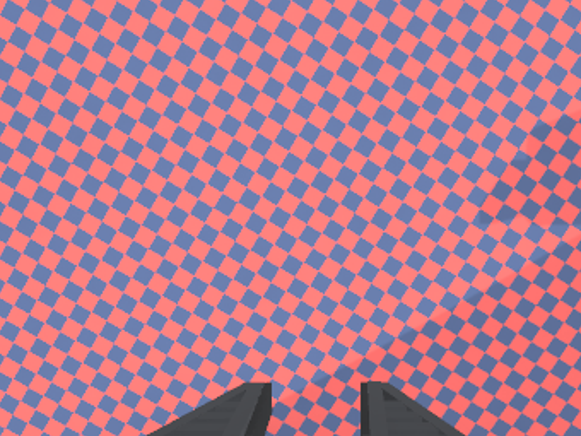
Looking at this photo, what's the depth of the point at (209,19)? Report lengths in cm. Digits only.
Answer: 29.7
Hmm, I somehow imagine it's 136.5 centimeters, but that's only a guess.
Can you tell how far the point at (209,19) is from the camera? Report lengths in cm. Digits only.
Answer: 29.7
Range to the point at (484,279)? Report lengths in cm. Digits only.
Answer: 29.8
